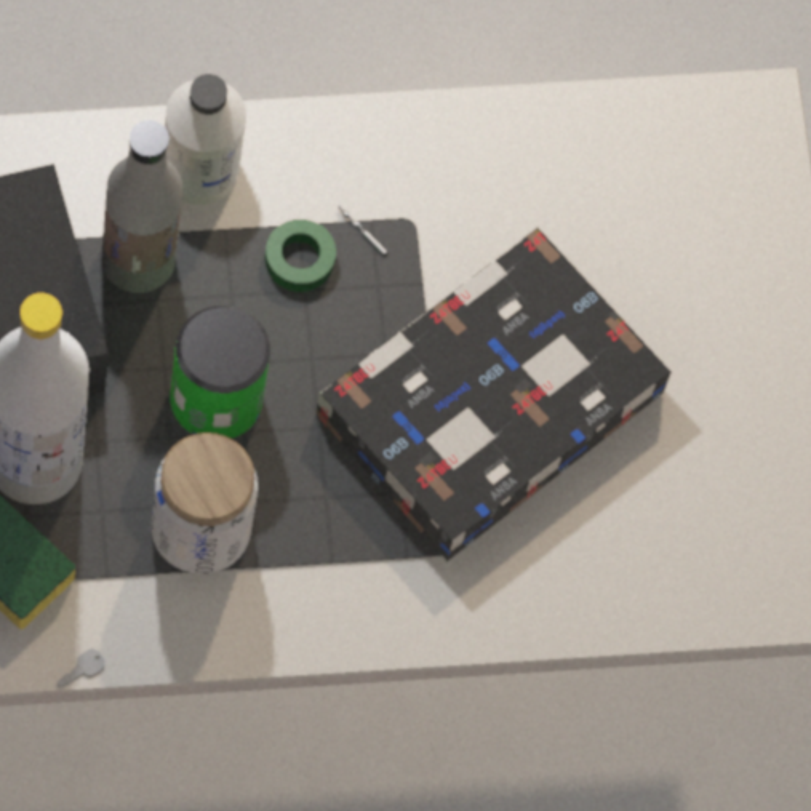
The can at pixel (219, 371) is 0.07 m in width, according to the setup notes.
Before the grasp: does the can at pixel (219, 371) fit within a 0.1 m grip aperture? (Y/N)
Y
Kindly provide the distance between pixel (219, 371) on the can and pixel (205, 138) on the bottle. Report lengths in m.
0.19 m
